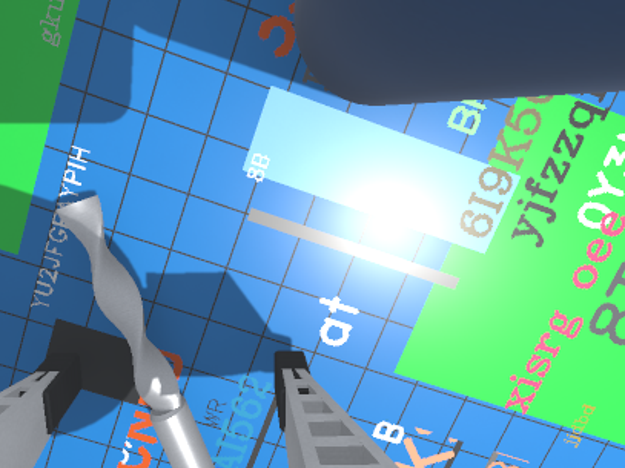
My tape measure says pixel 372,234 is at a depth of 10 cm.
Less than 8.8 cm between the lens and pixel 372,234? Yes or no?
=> No.
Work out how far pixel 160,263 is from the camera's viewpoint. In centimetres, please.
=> 9.1 cm.
